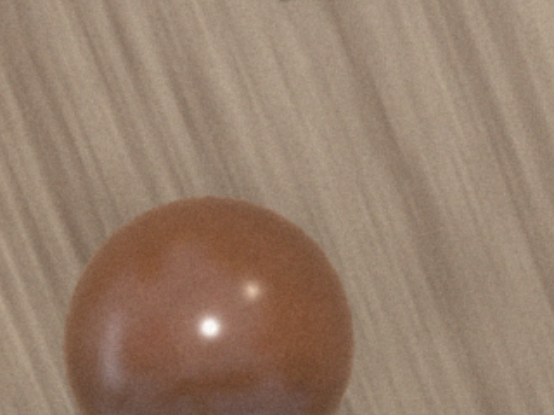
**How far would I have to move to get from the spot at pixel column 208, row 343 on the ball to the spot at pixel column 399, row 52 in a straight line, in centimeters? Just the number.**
8.4

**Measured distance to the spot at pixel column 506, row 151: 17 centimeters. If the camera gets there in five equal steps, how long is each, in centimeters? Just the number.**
3.4

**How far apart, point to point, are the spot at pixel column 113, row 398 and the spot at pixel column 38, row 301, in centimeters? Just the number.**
6.2

